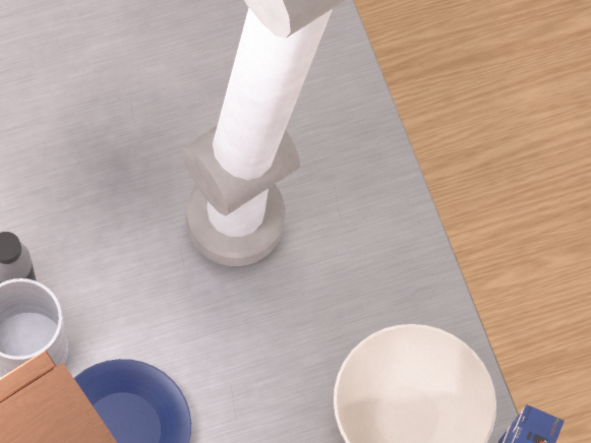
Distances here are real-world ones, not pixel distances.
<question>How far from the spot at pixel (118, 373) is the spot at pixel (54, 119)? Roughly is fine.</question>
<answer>~30 cm</answer>
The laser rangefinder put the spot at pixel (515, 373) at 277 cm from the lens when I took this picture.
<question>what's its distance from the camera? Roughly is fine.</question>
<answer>277 cm</answer>
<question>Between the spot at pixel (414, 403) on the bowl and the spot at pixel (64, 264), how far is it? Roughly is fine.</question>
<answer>~40 cm</answer>
